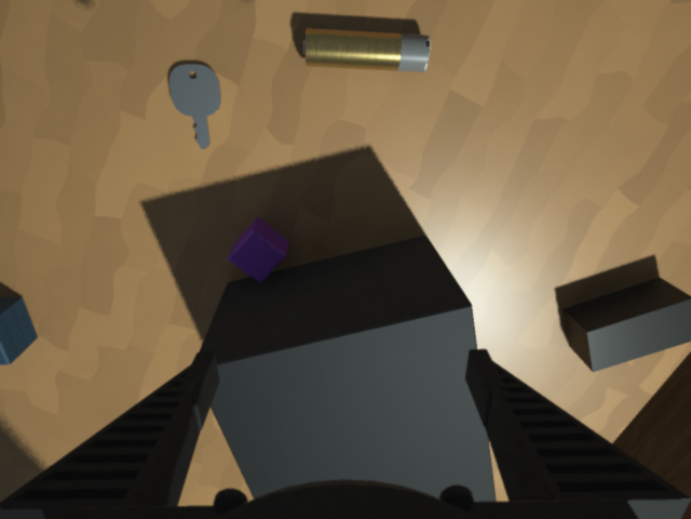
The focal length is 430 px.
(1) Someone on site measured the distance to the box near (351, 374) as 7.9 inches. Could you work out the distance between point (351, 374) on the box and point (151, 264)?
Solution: Around 5.8 inches
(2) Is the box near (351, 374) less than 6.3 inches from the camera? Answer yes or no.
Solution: No
